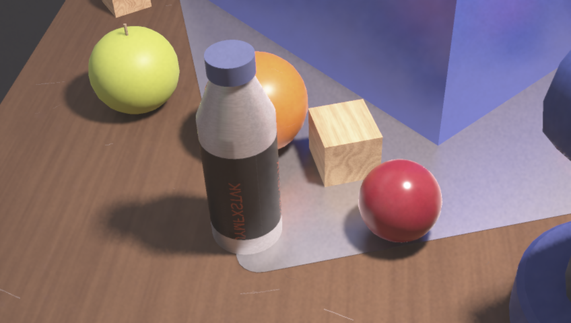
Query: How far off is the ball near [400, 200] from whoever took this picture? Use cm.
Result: 49 cm
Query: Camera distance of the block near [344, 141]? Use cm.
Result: 55 cm
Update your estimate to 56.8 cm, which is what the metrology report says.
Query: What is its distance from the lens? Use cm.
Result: 56.8 cm
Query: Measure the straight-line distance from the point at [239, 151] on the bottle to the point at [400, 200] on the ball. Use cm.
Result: 11.5 cm
